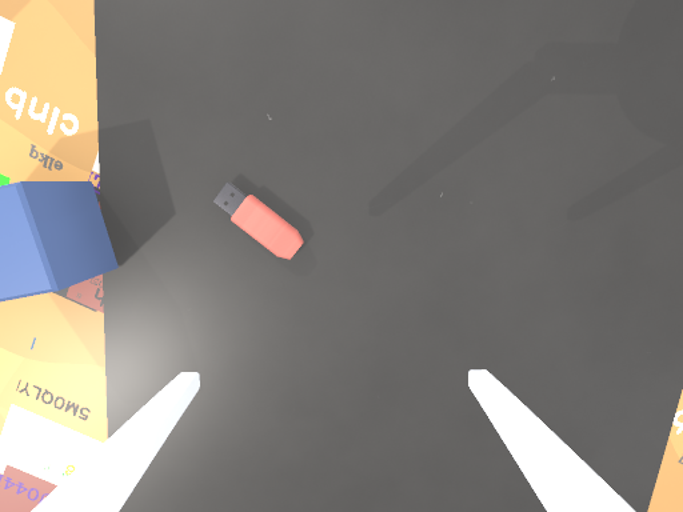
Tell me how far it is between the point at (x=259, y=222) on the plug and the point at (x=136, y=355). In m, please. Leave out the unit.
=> 0.105
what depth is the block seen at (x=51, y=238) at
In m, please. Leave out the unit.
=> 0.163
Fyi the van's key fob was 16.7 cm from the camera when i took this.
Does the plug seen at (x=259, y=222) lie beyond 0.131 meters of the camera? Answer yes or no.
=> yes
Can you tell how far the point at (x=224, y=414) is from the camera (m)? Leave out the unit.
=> 0.22
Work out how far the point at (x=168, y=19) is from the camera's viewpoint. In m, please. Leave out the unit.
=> 0.181
